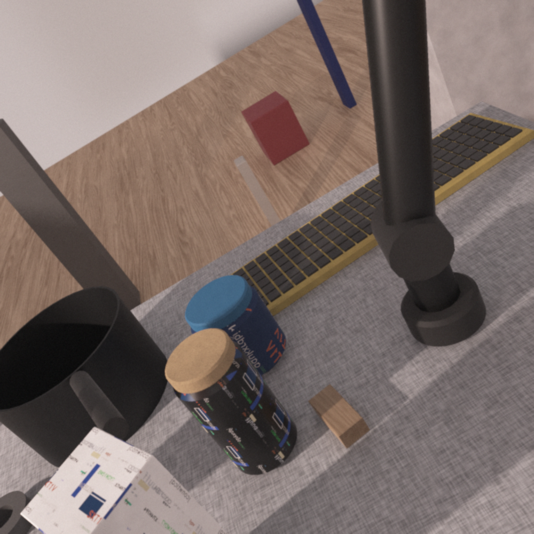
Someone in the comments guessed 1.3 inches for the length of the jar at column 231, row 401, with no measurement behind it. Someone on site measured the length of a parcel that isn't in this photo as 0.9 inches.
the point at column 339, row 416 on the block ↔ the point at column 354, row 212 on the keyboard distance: 13.5 inches
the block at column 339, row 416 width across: 1.1 inches
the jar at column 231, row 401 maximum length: 5.8 inches
